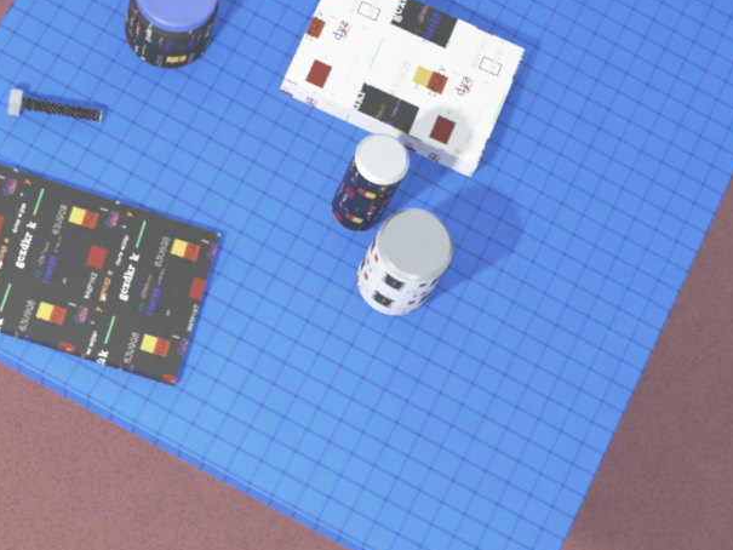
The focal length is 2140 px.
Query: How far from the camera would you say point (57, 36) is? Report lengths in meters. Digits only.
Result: 2.17
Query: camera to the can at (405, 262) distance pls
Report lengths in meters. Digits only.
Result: 2.04
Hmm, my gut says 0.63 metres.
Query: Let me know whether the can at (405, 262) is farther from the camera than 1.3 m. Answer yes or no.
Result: Yes.
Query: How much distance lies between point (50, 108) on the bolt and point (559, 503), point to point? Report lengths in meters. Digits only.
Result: 0.63
